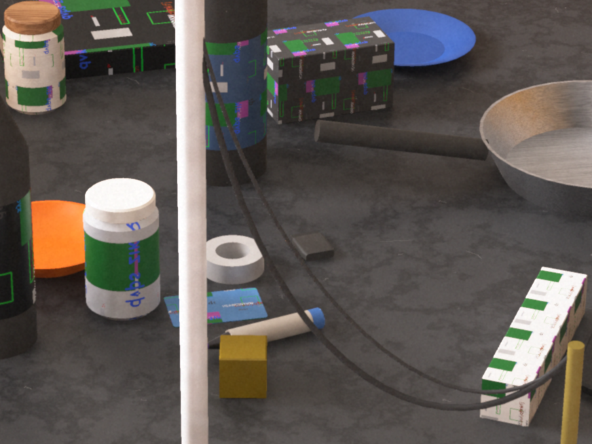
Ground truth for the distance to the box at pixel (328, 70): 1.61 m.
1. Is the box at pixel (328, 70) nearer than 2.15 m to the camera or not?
yep
